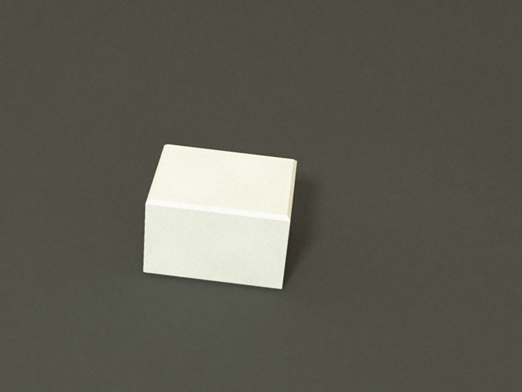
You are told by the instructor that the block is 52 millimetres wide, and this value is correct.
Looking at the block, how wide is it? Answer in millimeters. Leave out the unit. 52
